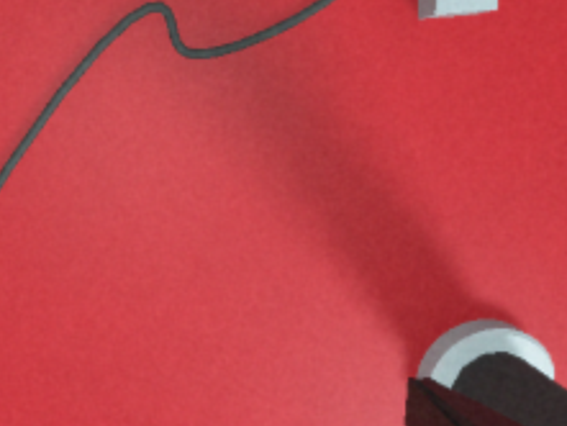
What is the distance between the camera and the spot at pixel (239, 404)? 0.424 meters.
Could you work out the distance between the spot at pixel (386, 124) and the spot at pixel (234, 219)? 0.115 meters.
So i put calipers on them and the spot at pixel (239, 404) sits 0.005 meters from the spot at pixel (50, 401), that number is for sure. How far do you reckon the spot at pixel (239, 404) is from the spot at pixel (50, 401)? It looks closer to 0.137 meters, so I'd double-check that 0.005 meters.
